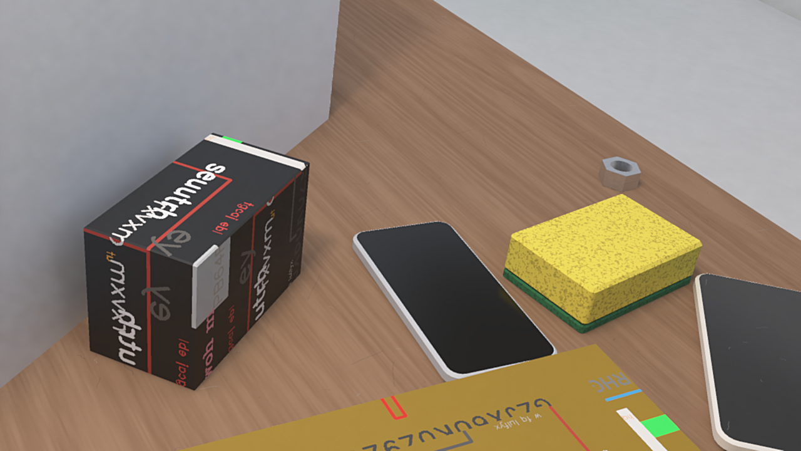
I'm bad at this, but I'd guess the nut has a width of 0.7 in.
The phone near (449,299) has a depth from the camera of 22.4 in.
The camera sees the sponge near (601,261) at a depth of 22.8 in.
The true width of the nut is 1.1 in.
